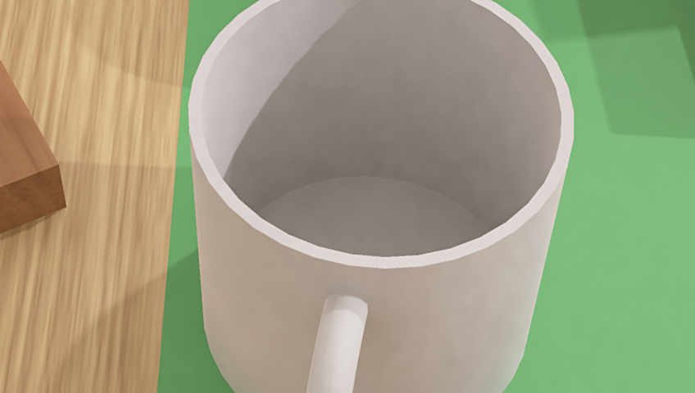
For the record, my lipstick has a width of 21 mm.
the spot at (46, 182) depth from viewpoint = 450 mm
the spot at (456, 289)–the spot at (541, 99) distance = 60 mm
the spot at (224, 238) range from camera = 372 mm
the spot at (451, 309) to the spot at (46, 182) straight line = 139 mm
